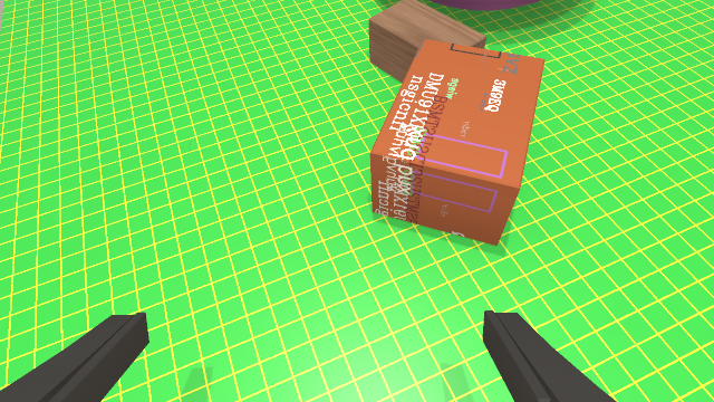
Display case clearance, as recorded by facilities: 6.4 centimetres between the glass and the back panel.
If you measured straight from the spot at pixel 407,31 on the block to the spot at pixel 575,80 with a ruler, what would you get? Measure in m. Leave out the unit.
0.114
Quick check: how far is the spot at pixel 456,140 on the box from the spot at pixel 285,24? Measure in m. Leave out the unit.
0.208
